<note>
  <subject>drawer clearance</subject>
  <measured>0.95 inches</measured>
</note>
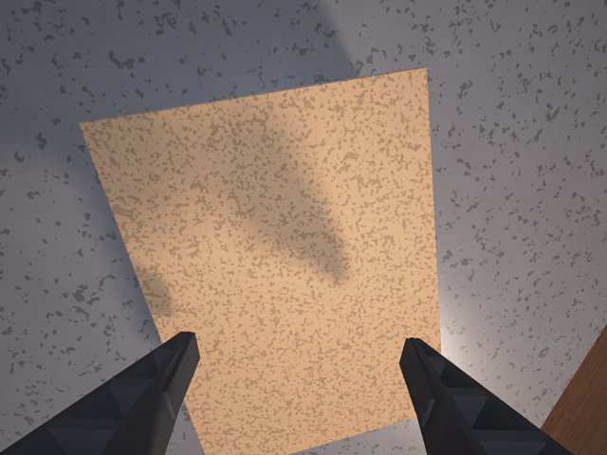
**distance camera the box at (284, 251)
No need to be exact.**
5 inches

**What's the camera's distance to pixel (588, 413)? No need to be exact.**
57 inches

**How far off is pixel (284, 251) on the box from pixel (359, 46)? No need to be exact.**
6 inches

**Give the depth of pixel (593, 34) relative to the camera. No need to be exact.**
8 inches

